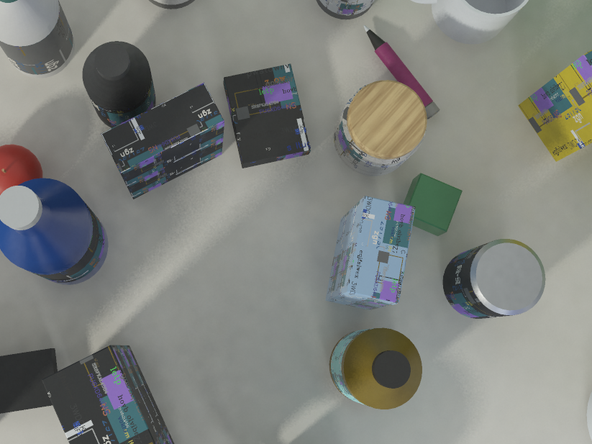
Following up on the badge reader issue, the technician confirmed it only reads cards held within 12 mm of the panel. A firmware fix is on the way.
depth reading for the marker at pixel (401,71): 1095 mm
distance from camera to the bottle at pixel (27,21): 951 mm
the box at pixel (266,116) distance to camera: 1068 mm
